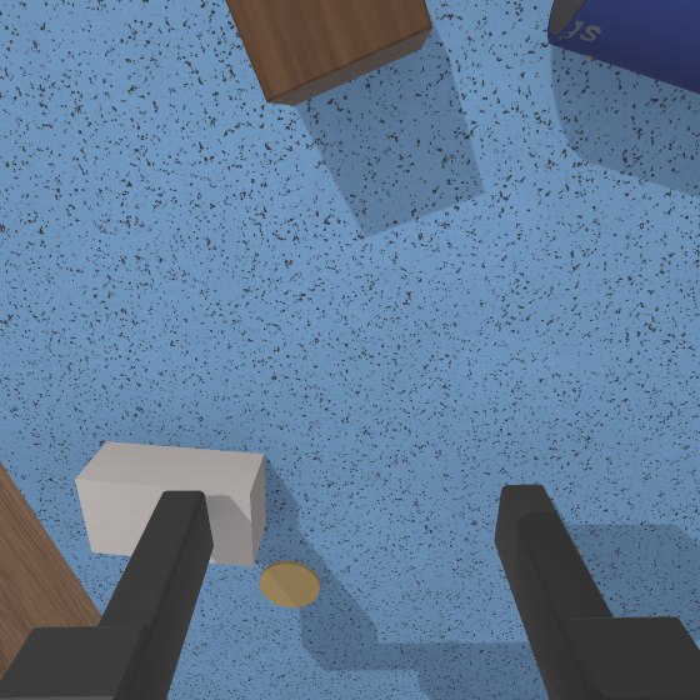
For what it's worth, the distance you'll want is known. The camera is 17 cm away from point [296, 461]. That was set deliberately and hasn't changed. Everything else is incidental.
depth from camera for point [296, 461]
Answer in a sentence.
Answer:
Measured from the camera, point [296, 461] is 17 cm away.
